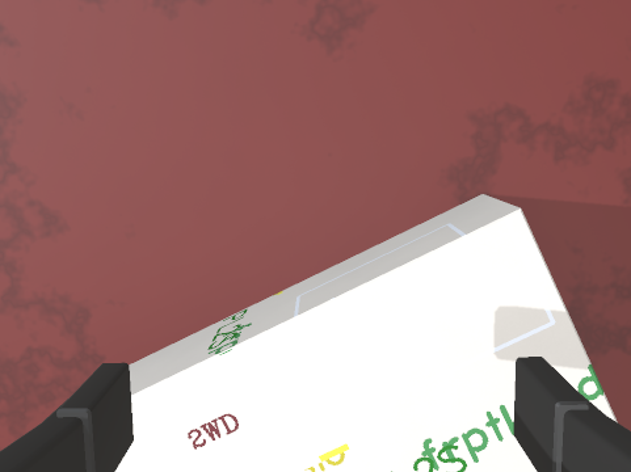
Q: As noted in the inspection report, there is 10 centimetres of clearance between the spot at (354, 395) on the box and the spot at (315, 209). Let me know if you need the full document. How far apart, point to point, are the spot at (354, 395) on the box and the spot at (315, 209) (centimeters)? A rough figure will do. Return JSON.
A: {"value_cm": 10}
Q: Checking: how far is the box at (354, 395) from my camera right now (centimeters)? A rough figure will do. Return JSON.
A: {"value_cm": 27}
